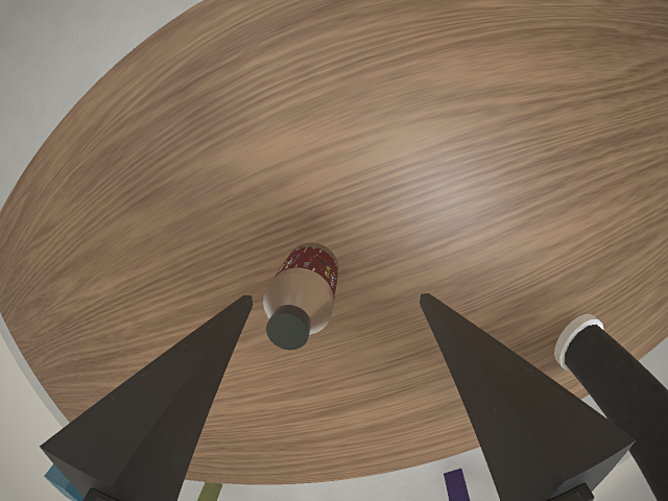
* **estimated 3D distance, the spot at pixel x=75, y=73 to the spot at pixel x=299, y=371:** 1997 millimetres
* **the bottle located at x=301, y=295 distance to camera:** 211 millimetres
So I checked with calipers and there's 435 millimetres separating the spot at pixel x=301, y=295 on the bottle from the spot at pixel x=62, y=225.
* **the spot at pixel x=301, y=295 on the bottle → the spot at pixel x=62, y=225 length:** 435 millimetres
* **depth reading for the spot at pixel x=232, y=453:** 440 millimetres
